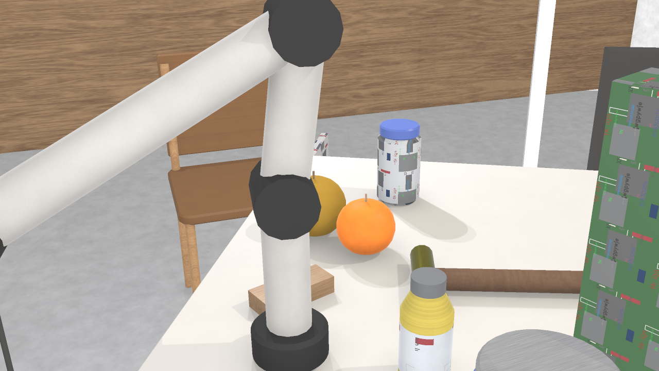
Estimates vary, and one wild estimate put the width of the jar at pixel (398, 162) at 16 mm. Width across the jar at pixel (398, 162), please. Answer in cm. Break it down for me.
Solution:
Depth ≈ 92.5 cm
Edge pixels: (377, 162), (420, 162)
Size in the image = 420 - 377 = 43 px
Focal length ≈ 660 px
Physical size = depth · size in the image / focal length = 92.5 · 43 / 660 = 6.0 cm
